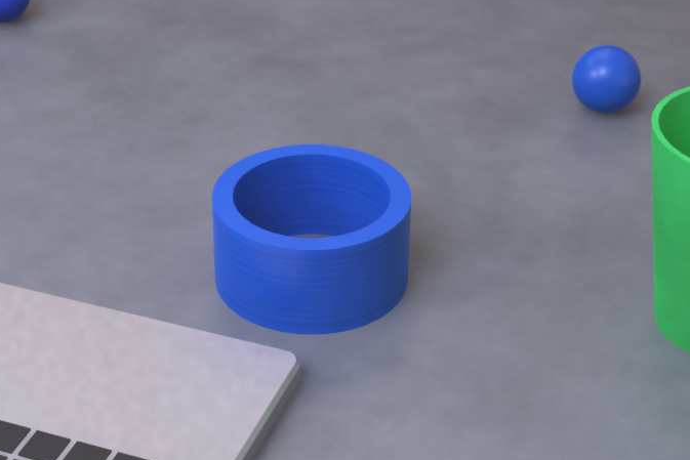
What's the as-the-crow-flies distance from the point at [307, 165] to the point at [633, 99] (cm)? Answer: Around 22.7 cm
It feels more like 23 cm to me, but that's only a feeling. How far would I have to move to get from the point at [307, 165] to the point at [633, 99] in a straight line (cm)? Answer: Around 22.7 cm
